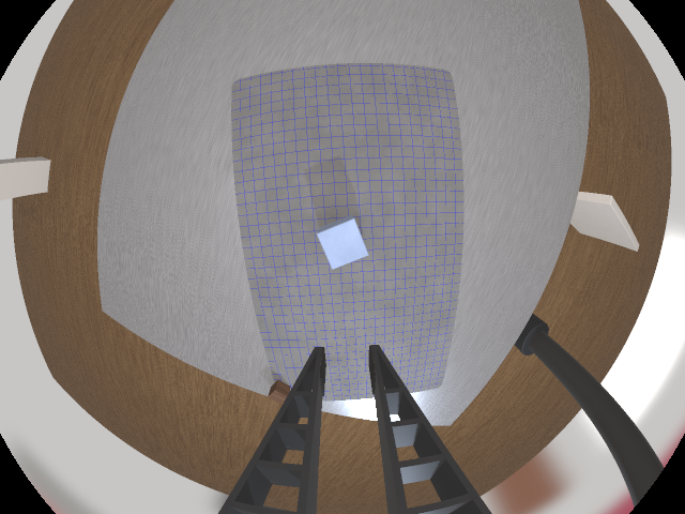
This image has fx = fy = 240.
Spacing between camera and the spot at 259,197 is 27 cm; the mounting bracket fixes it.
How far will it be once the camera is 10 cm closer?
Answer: 17 cm
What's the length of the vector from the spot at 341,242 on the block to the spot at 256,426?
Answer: 154.3 cm
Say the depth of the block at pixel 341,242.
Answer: 24.4 cm
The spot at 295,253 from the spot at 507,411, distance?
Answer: 201.1 cm
